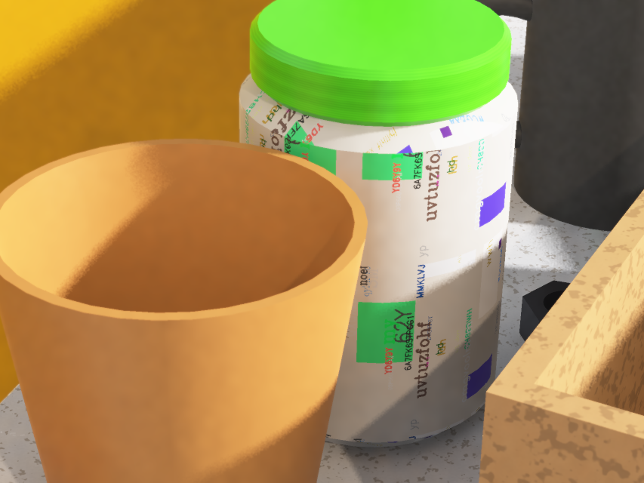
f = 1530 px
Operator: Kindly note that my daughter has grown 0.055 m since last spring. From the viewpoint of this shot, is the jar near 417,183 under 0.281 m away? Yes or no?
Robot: no
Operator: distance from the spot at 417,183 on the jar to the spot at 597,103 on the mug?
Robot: 0.158 m
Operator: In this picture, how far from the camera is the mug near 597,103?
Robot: 0.518 m
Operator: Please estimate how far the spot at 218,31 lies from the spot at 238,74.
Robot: 0.075 m
